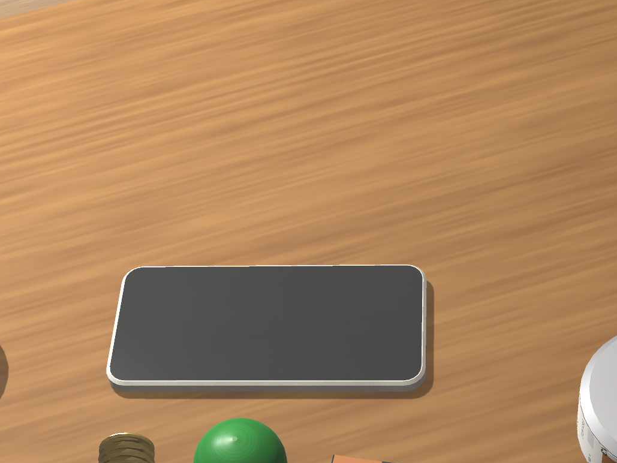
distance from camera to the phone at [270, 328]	77.1 centimeters.
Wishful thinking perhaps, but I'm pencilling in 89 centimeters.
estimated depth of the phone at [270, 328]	77.1 centimeters.
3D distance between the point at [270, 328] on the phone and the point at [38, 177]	18.1 centimeters.
